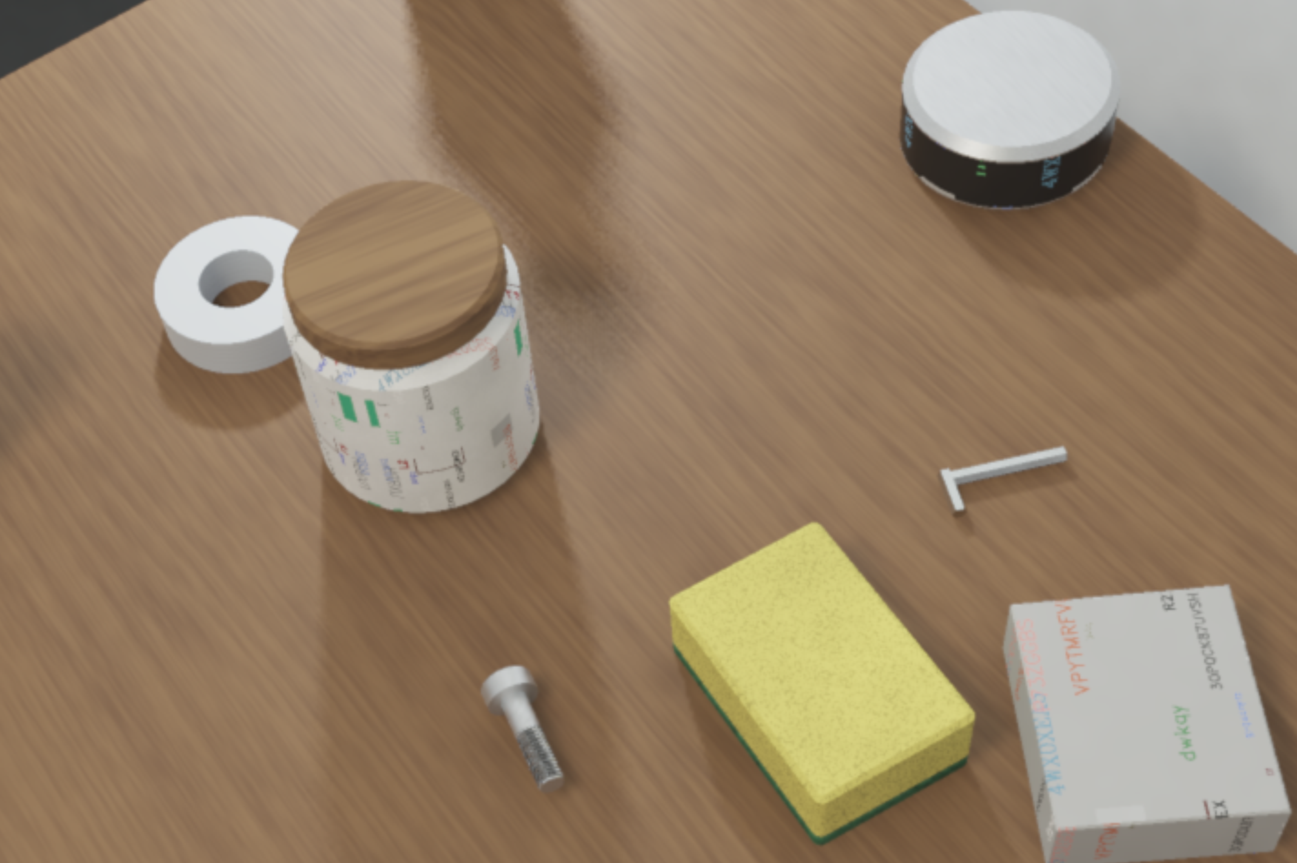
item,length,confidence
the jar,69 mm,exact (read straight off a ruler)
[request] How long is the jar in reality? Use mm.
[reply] 69
